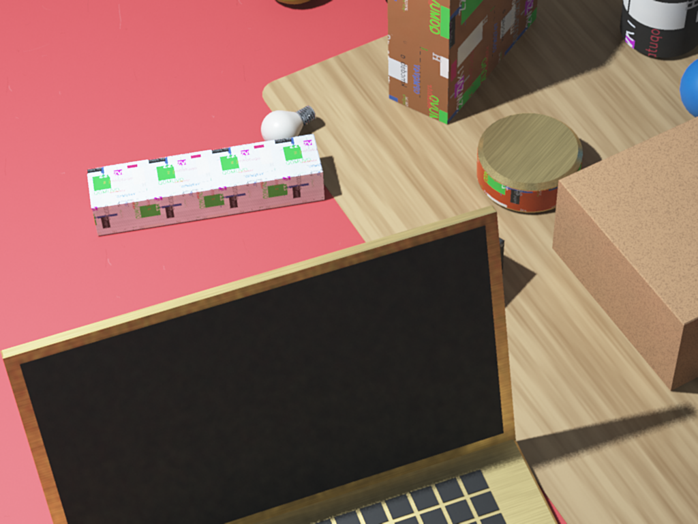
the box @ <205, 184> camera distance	139.7 cm.
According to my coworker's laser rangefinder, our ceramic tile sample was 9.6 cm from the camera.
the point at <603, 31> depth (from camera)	154.4 cm.
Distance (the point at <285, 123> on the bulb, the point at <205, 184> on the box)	9.5 cm.
